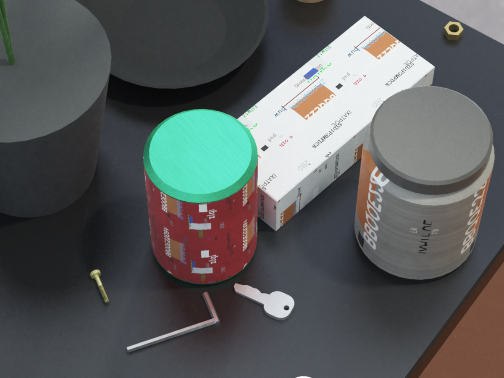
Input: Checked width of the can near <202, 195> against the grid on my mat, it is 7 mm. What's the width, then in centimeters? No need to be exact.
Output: It looks closer to 7 centimetres, so I'd double-check that 7 mm.
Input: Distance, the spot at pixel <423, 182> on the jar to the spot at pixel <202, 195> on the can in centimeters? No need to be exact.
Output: 14 centimetres
